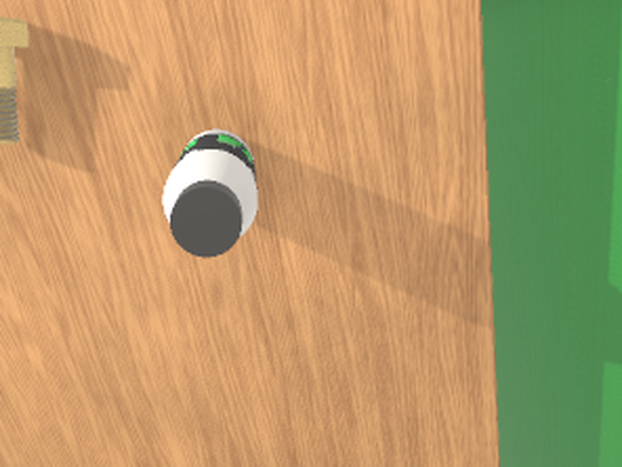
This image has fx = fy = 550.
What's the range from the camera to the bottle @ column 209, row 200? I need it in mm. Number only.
221
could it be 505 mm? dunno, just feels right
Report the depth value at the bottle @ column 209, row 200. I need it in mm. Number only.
221
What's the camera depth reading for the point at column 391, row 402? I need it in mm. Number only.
399
